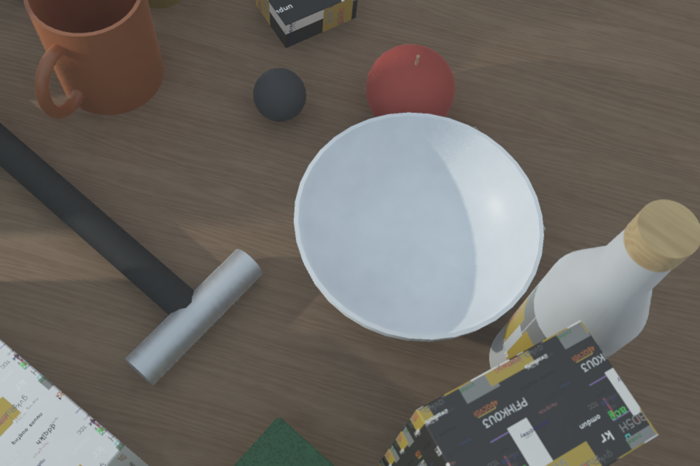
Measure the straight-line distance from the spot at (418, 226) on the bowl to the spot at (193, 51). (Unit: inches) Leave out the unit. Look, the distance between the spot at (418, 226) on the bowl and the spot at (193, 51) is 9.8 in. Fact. 9.8
